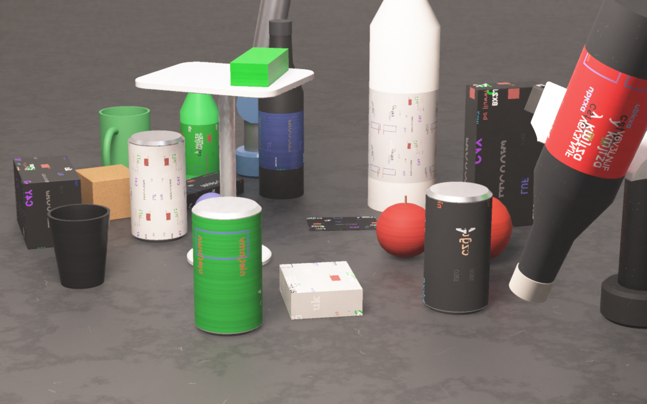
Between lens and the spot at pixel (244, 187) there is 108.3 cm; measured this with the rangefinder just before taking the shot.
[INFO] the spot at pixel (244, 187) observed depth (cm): 108.3
